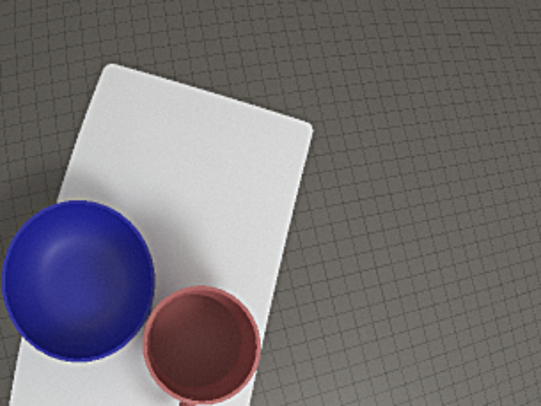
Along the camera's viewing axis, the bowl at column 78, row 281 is 18.7 inches out.
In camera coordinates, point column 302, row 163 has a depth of 21.1 inches.
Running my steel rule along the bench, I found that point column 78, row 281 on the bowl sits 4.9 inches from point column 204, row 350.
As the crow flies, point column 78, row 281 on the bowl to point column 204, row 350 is 4.9 inches.
